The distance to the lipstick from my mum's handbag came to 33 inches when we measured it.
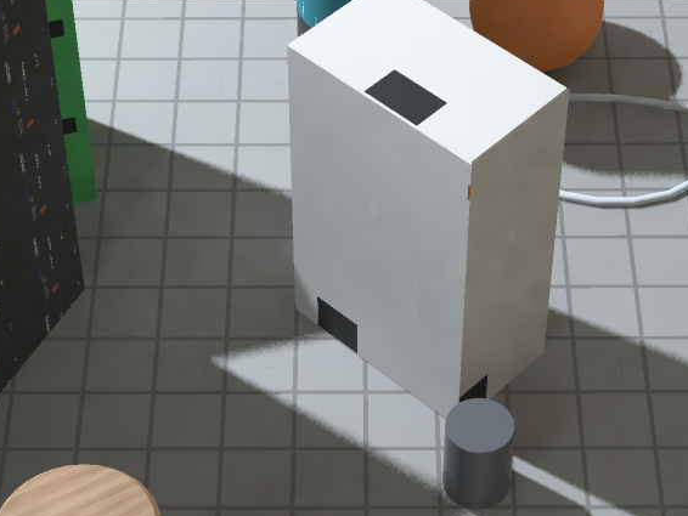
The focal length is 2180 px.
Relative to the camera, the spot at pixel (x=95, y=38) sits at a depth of 43.9 inches.
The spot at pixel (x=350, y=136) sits 34.5 inches from the camera.
